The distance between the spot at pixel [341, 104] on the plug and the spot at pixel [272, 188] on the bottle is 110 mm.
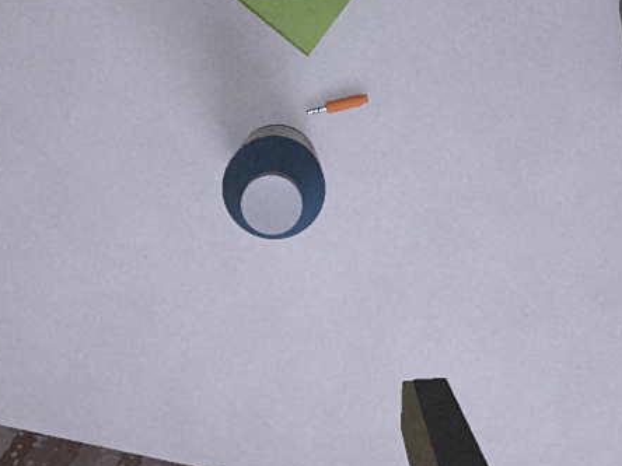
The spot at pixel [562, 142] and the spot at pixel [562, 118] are 14 mm apart.
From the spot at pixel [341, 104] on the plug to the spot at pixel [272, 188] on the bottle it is 110 mm.
